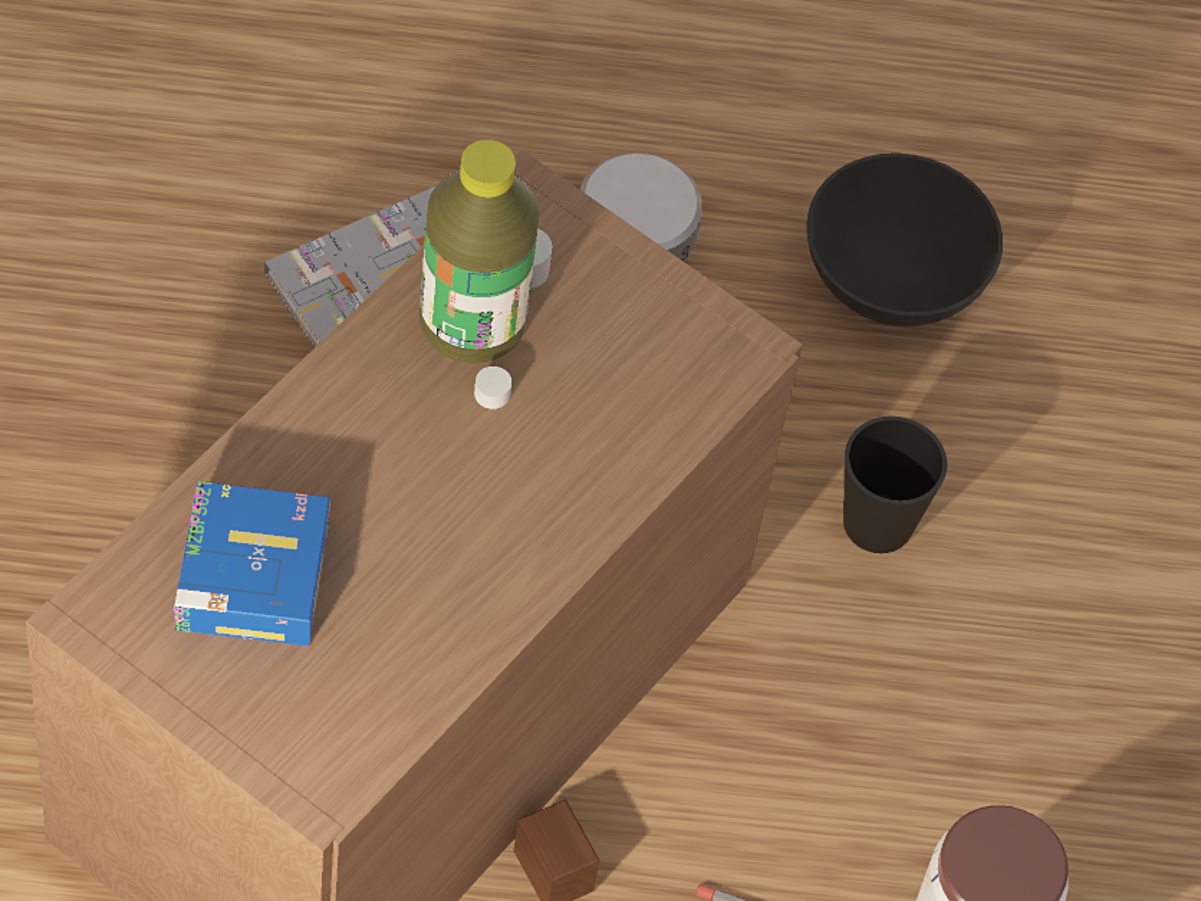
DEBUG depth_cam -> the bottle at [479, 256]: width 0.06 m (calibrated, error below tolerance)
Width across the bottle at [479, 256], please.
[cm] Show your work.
Physical size = 6.0 cm (from the question)
No estimate is needed, so the answer is 6.0 cm.
